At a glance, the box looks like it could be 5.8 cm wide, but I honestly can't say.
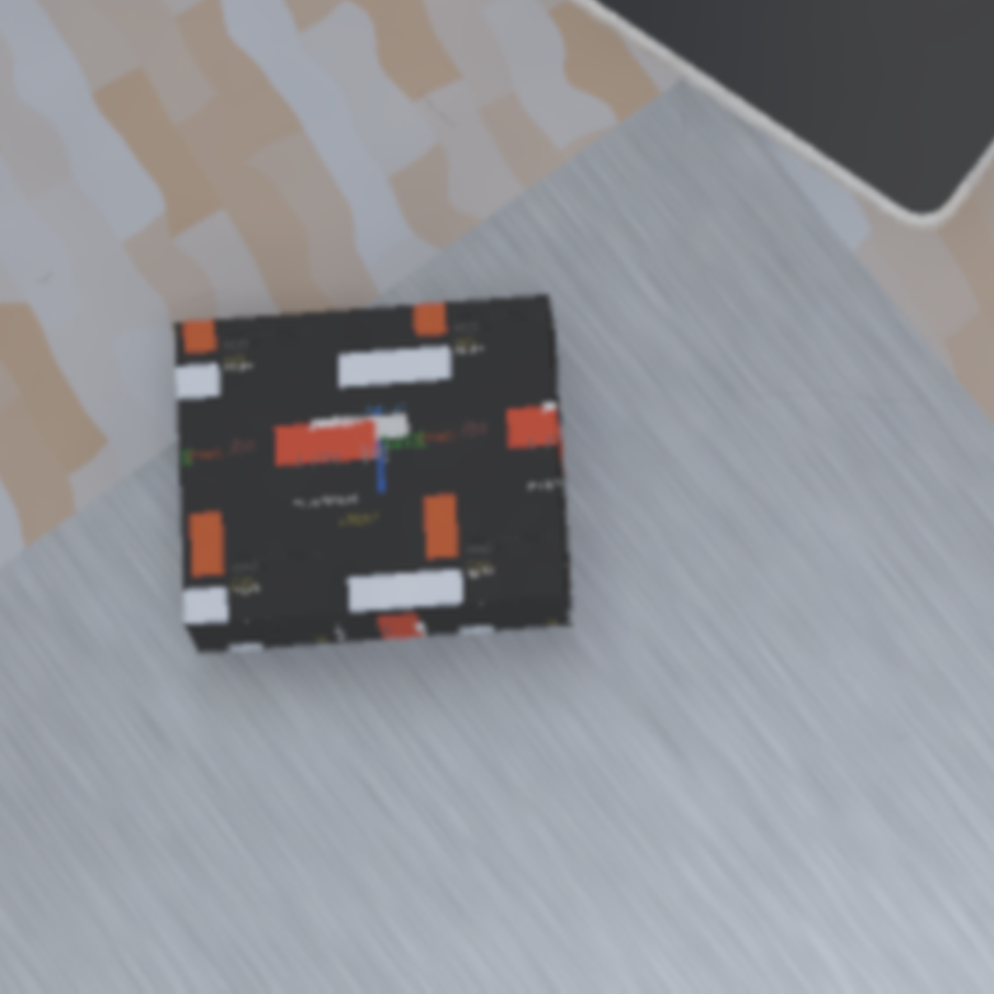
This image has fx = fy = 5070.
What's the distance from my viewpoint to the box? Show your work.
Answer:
Real size ≈ 8.9 cm
Edge pixels: (181, 488), (561, 459)
Apparent size = √((561 − 181)² + (488 − 459)²) = 381 px
Depth = focal length × real size ÷ apparent size = 5070 × 8.9 ÷ 381 = 118.4 cm
